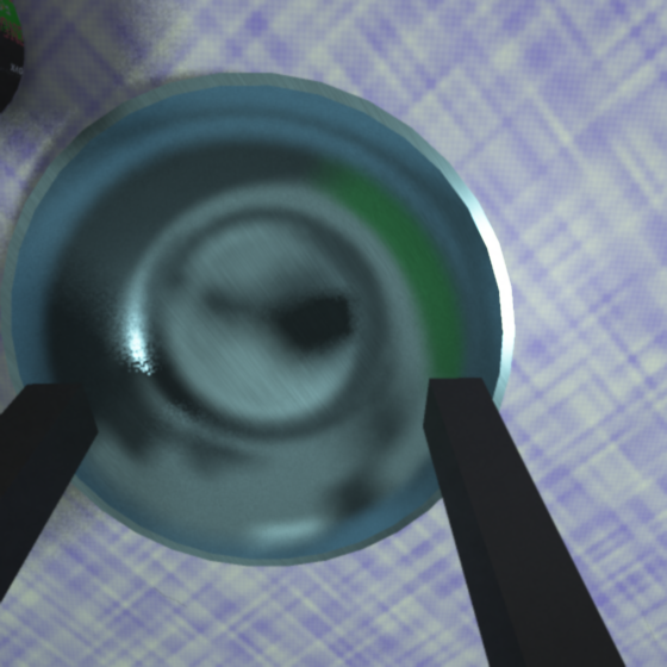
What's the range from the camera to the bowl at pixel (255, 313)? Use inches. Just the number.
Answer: 6.6
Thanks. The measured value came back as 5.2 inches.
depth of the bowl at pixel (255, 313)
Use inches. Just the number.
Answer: 5.2
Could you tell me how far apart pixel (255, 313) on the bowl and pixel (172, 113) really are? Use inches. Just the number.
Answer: 2.1
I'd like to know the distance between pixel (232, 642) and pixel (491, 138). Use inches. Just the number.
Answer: 7.1
